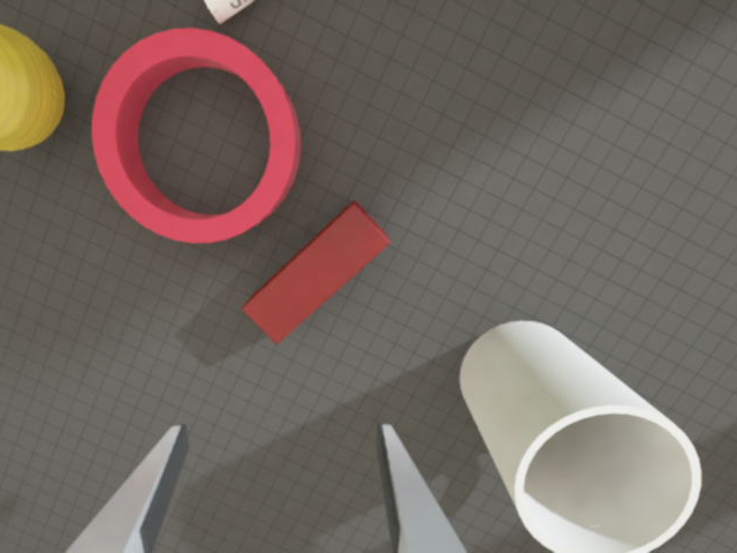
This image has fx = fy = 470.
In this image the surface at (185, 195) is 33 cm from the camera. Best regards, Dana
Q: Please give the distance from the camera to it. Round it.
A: 33 cm
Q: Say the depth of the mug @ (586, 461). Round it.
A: 32 cm
